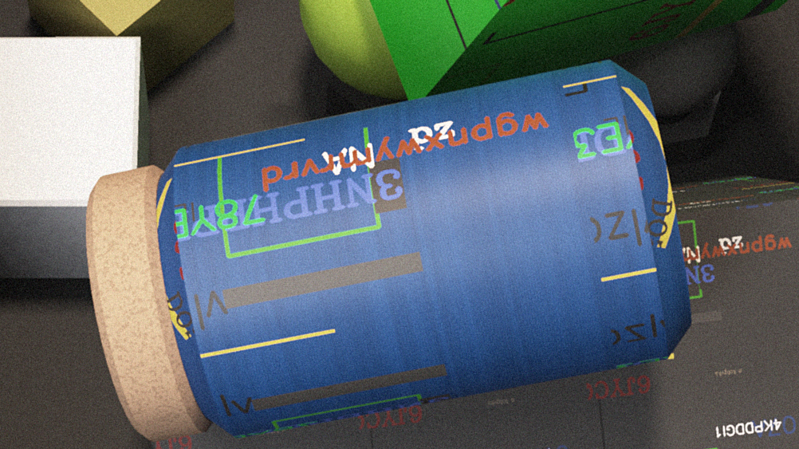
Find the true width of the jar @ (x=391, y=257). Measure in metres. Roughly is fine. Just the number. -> 0.06
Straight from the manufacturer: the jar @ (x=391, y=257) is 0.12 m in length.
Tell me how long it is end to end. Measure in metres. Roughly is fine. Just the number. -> 0.12
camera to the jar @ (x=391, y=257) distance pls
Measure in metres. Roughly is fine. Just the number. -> 0.44
